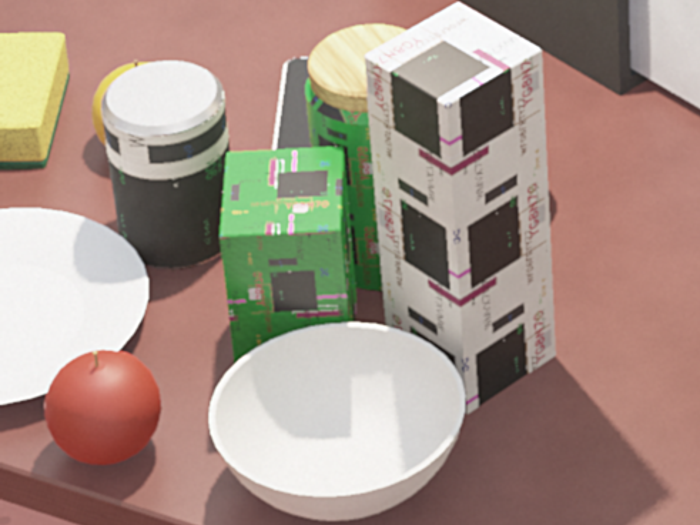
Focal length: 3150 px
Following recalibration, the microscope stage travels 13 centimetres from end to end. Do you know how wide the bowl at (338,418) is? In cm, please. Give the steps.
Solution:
Distance ≈ 175.0 cm
Edge pixels: (210, 421), (461, 421)
Size in the image = 461 - 210 = 251 px
Physical size = distance · size in the image / focal length = 175.0 · 251 / 3150 = 13.9 cm
